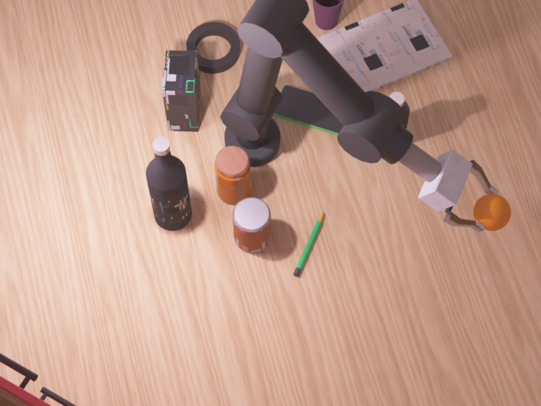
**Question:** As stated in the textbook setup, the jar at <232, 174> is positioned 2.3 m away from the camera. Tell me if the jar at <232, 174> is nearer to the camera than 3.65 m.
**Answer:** yes

